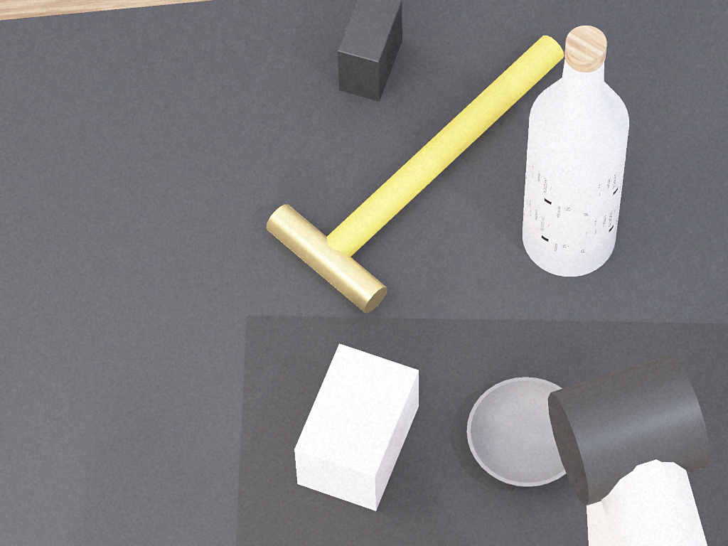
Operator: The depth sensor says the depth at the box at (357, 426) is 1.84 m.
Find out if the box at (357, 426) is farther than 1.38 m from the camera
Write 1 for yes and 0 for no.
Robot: 1
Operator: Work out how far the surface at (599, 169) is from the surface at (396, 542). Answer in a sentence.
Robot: A string stretched from the surface at (599, 169) to the surface at (396, 542) would measure 0.25 m.
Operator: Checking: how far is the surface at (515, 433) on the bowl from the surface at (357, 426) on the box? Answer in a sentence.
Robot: The 3D distance between the surface at (515, 433) on the bowl and the surface at (357, 426) on the box comes to 0.11 m.
